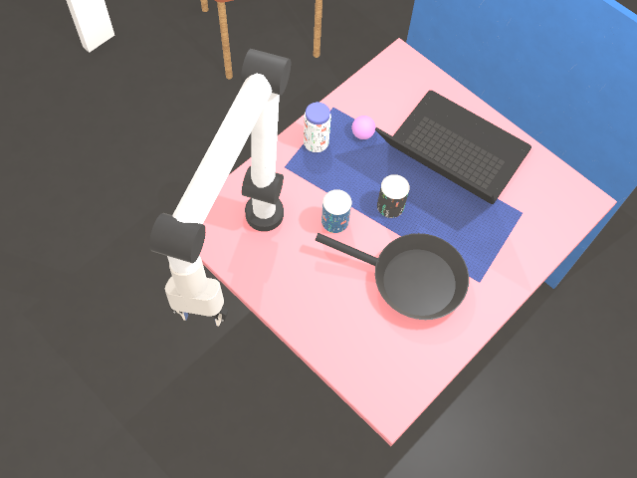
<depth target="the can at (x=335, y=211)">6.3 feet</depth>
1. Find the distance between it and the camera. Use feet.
6.3 feet
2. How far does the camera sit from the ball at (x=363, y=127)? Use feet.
About 6.9 feet
